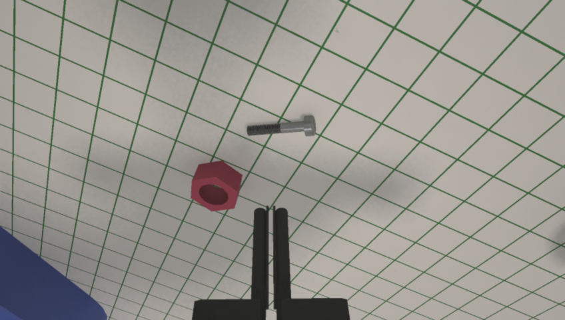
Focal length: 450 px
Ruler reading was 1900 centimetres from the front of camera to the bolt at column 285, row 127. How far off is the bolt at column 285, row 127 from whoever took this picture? 1900 centimetres can't be right. It looks like about 16 centimetres.
